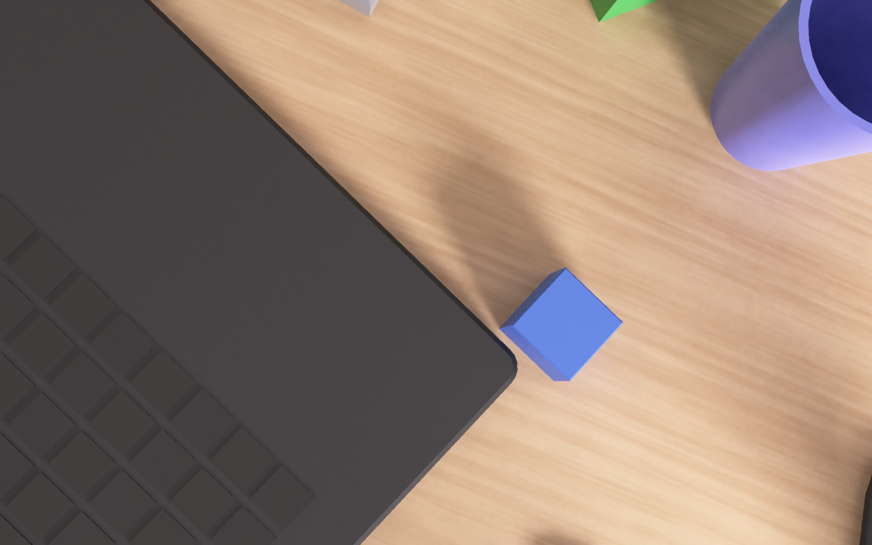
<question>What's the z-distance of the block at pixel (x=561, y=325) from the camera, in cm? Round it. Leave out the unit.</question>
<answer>40</answer>
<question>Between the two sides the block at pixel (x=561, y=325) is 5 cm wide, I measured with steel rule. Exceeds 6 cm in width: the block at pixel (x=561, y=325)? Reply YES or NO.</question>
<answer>NO</answer>
